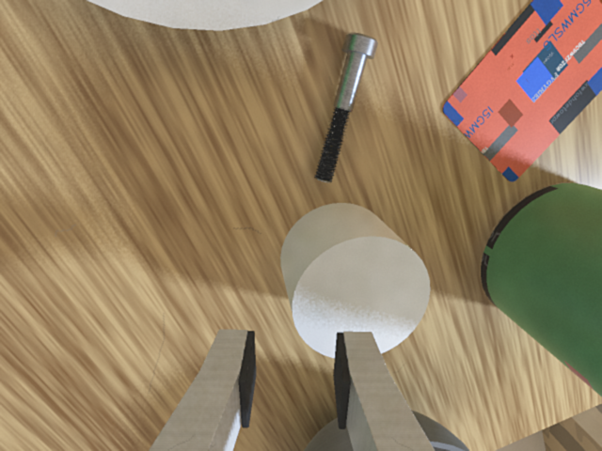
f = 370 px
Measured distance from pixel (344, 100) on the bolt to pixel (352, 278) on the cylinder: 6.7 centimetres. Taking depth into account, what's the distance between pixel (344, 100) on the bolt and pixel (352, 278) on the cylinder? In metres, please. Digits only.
0.067

